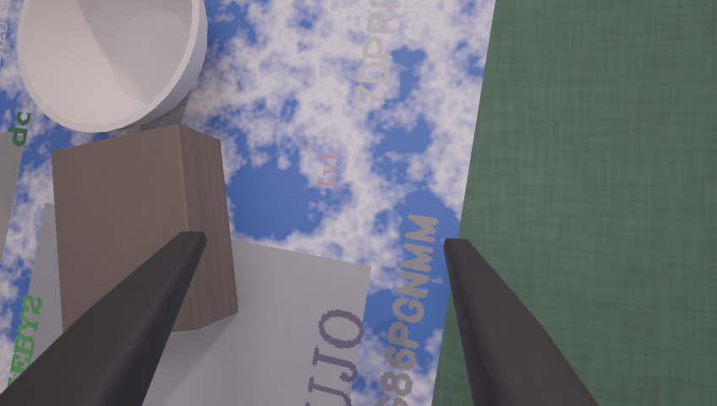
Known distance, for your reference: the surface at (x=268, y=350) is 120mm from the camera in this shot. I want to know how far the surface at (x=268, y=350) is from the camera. 120mm
